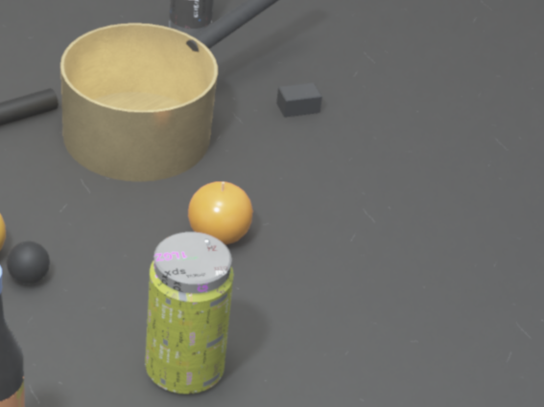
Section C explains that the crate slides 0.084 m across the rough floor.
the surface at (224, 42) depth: 1.8 m
